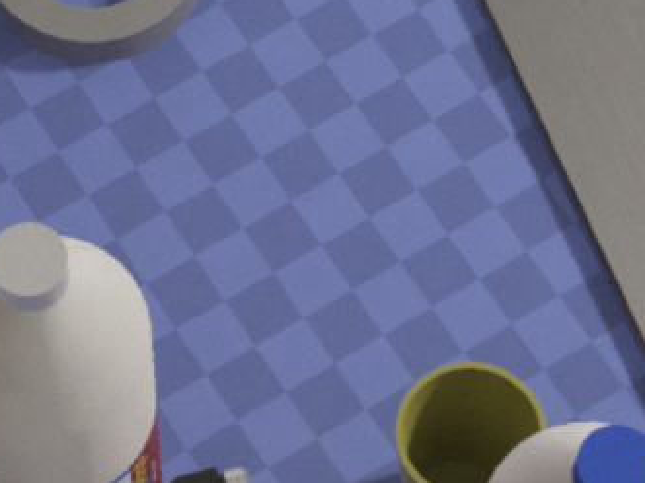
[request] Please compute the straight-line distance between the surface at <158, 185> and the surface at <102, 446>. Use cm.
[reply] 29 cm
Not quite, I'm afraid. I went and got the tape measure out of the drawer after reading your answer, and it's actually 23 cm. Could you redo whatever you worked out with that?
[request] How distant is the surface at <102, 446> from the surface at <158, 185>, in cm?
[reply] 23 cm
